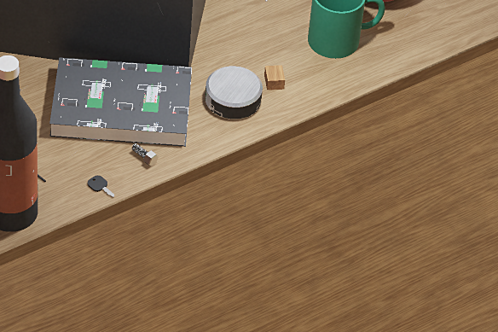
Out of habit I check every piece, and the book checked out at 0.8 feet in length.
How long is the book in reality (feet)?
0.8 feet

